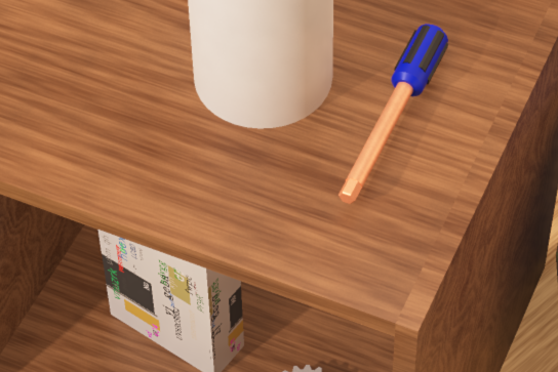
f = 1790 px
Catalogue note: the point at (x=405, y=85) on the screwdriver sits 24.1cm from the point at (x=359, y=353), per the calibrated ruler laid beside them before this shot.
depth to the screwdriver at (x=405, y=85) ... 71.9cm.
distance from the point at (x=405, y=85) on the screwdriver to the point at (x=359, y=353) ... 24.1cm.
